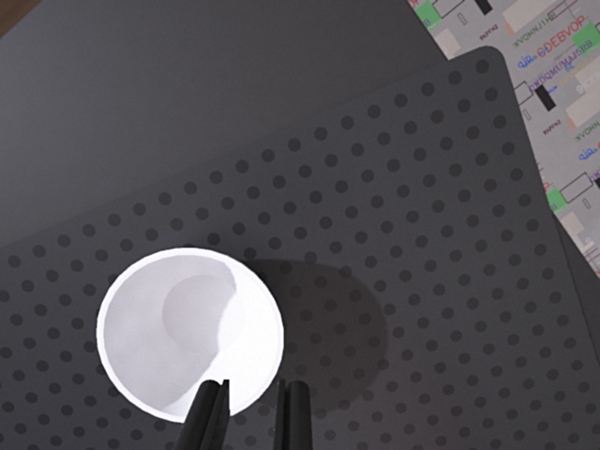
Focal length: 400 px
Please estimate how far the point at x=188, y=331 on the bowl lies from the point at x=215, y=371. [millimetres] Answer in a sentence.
Going straight from the point at x=188, y=331 on the bowl to the point at x=215, y=371 covers 28mm.
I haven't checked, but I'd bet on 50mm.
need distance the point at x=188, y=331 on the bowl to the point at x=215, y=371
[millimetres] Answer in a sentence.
A straight line from the point at x=188, y=331 on the bowl to the point at x=215, y=371 would be 28mm long.
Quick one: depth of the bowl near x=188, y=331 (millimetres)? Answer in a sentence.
The z-distance from the camera to the bowl near x=188, y=331 is 234mm.
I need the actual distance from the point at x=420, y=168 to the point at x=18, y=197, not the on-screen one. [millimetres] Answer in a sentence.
The direct distance between the point at x=420, y=168 and the point at x=18, y=197 works out to 225mm.
